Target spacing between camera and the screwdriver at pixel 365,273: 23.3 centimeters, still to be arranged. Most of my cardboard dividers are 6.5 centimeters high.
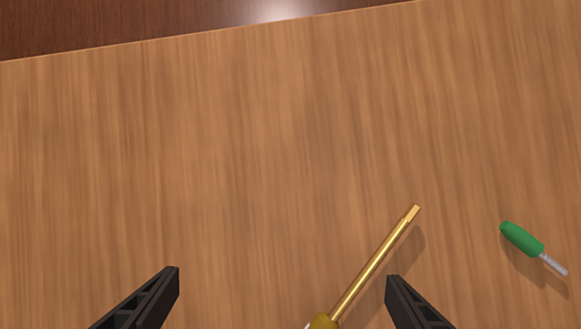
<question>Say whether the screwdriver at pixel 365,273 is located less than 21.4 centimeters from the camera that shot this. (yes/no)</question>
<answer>yes</answer>
